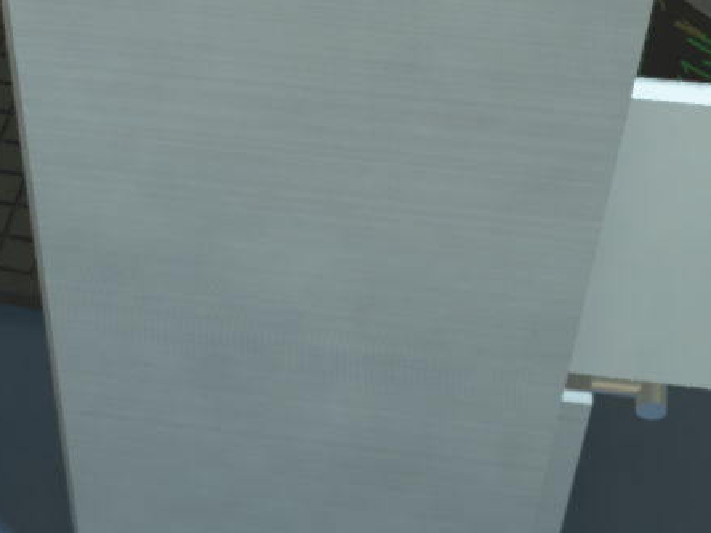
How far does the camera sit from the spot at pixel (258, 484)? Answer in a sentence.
Its depth is about 634 millimeters.
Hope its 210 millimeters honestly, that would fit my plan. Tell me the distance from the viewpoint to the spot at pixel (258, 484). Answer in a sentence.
Its depth is about 634 millimeters.
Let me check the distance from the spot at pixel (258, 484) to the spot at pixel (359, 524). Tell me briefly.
Looks like 39 millimeters.
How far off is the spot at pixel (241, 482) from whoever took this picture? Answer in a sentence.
It's roughly 634 millimeters from the lens.
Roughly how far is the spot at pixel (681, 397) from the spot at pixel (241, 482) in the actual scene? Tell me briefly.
approx 245 millimeters
